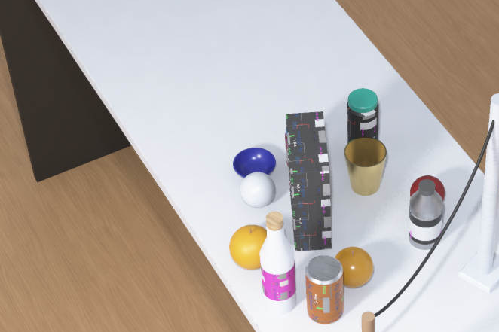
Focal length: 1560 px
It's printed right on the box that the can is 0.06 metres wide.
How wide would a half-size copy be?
0.03 metres
